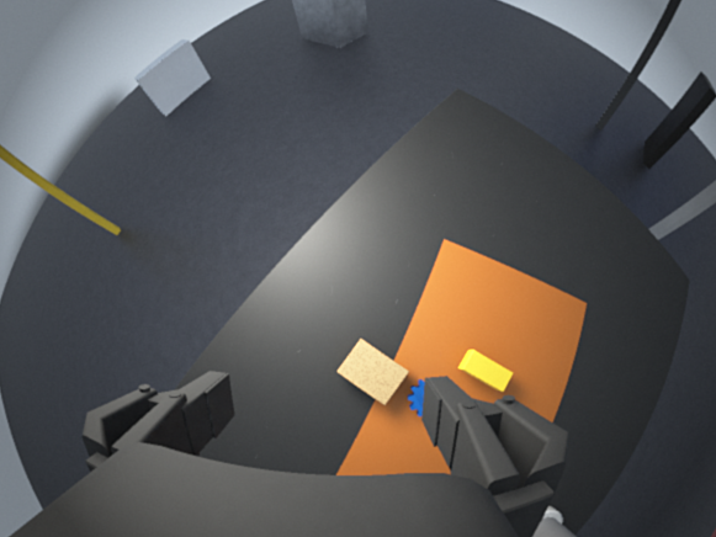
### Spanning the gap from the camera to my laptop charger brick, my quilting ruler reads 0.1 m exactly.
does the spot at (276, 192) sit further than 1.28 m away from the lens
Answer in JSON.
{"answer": true}

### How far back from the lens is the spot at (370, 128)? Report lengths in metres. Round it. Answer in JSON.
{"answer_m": 1.62}

